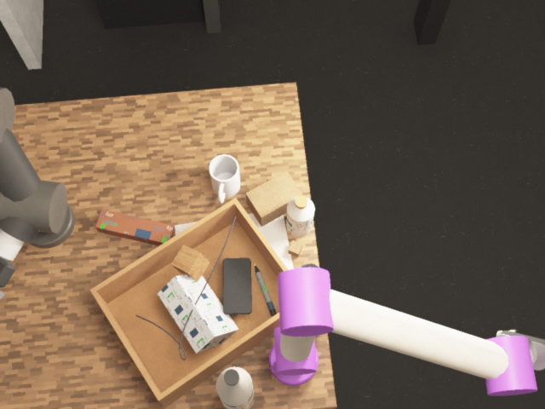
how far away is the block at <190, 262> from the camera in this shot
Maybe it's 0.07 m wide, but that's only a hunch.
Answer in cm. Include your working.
Physical size ≈ 7.2 cm
Edges: (177, 254), (203, 271)
Size in the image = √((203 - 177)² + (271 - 254)²) = 31 px
Focal length ≈ 720 px
Depth = focal length · physical size / size in the image = 720 · 7.2 / 31 = 167.2 cm
